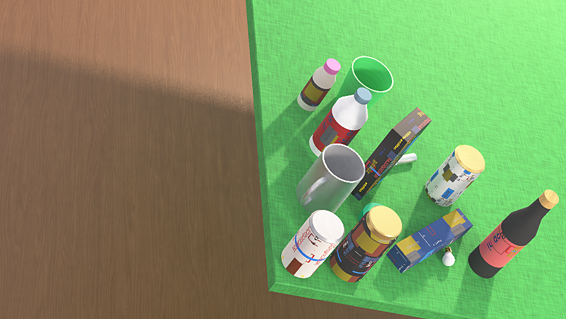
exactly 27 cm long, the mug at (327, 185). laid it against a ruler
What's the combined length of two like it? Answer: 54 cm.
